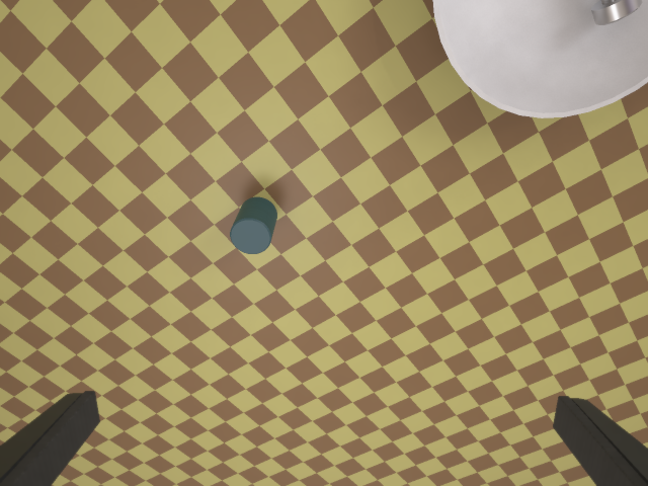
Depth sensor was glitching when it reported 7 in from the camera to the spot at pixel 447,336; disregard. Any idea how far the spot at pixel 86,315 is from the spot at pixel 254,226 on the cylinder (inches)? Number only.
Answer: 8.3
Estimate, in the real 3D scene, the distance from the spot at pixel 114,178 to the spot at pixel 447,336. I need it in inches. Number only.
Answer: 12.4
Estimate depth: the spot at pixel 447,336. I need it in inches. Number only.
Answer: 15.3
